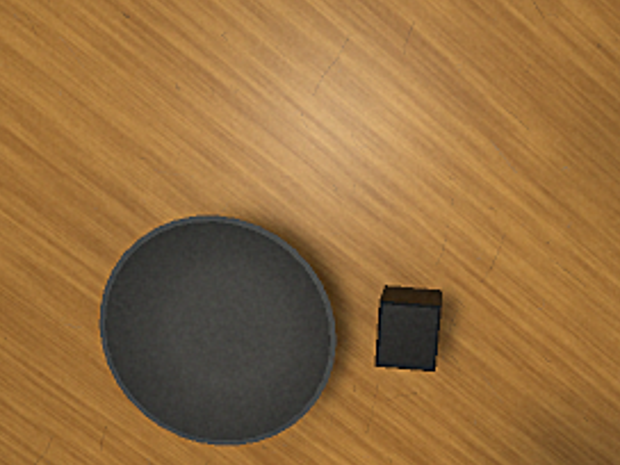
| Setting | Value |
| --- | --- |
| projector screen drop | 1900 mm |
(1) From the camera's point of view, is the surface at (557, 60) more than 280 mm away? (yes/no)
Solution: yes
